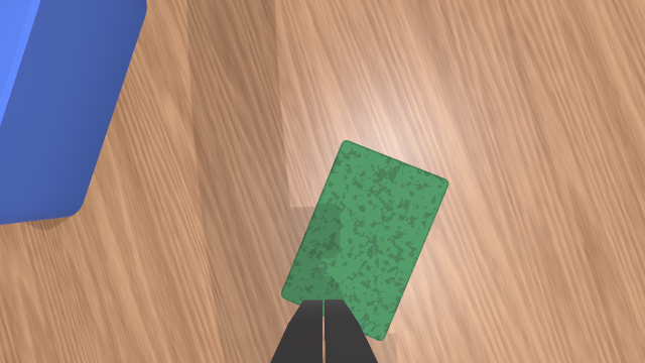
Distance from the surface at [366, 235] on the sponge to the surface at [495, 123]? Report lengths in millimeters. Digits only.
99
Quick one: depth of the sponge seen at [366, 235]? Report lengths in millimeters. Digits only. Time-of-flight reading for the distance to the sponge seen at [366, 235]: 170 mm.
170
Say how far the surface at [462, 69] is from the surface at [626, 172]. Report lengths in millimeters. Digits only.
109
